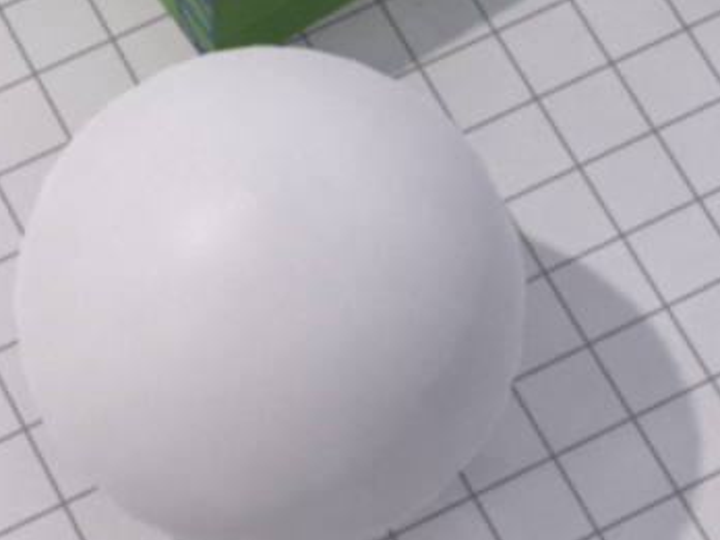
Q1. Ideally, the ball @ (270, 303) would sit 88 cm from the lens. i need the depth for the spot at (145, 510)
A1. 40.9 cm.

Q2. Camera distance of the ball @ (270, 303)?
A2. 38.8 cm.

